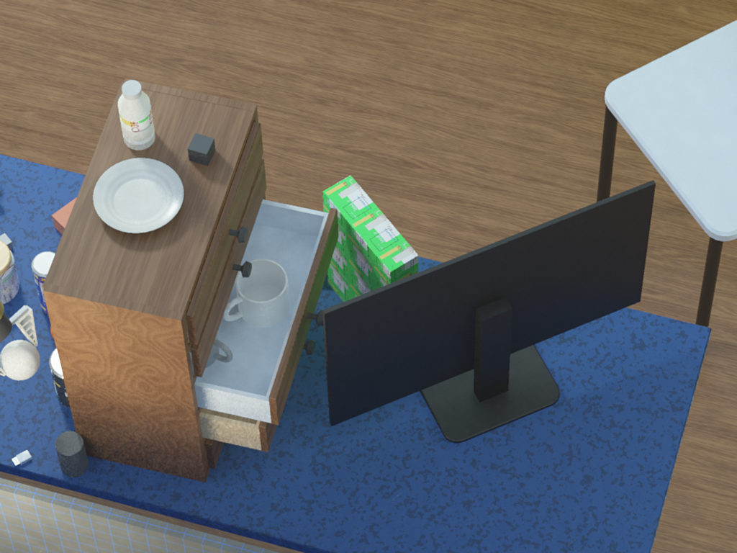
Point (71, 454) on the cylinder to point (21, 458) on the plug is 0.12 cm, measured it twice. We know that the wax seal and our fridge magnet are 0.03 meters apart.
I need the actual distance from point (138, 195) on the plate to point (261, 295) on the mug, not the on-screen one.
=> about 0.35 meters
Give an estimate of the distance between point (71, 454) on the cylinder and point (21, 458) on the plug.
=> 0.12 cm can't be right. It looks like about 0.12 meters.
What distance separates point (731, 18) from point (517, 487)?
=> about 1.93 meters
